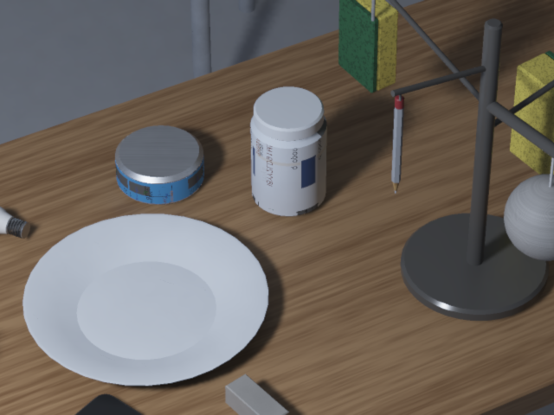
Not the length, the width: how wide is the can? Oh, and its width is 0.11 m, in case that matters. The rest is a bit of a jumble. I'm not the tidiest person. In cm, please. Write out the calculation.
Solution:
Physical size ≈ 11.0 cm (as stated)
There's nothing to calculate: the width is 11.0 cm.
